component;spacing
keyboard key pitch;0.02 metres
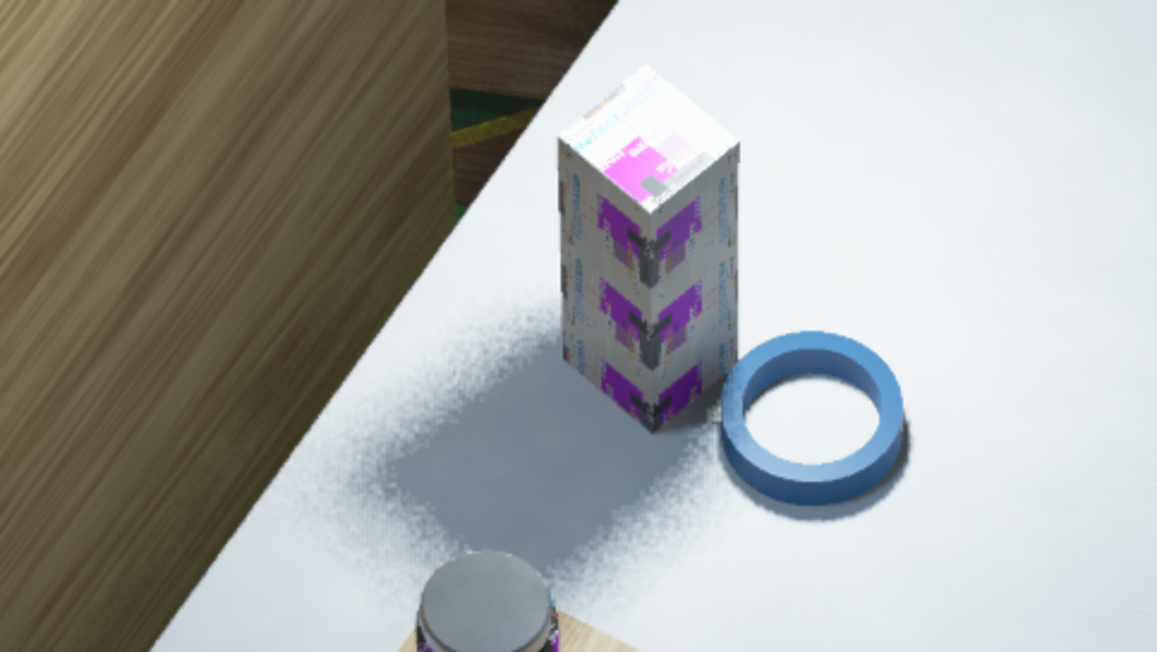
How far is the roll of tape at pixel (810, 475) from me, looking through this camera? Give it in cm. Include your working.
Actual size ≈ 9.7 cm
Endpoints: (722, 418), (901, 418)
Size in the image = 901 - 722 = 179 px
Focal length ≈ 7750 px
Depth = focal length * actual size / size in the image = 7750 * 9.7 / 179 = 420.0 cm
